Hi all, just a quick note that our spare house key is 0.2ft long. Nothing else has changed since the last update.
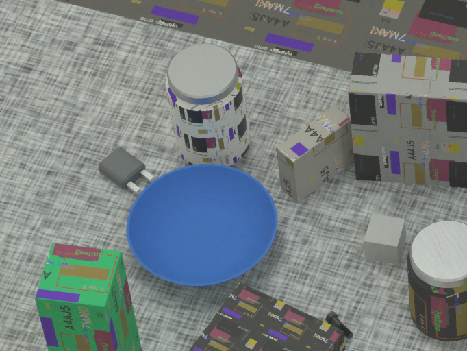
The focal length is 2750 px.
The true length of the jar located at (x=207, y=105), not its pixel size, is 0.5ft.
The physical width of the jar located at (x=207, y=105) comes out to 0.3ft.
